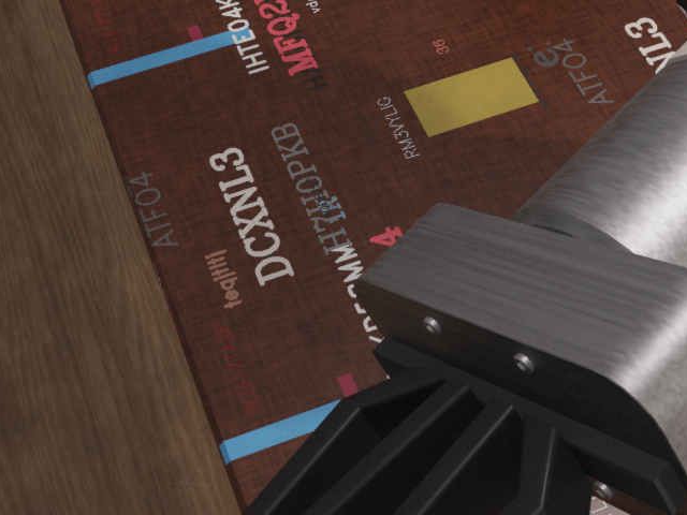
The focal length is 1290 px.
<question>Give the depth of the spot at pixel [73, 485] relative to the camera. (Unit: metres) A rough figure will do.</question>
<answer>I'd say 1.28 m.</answer>
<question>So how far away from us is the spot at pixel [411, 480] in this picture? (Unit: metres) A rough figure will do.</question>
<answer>I'd estimate 0.29 m.</answer>
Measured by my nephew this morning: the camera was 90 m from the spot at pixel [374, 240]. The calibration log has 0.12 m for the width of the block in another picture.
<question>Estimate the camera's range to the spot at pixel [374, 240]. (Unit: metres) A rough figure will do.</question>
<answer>I think there's been a mix-up: it looks like 0.5 m, not 90 m.</answer>
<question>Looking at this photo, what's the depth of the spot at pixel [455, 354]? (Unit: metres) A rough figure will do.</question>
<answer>0.31 m or so.</answer>
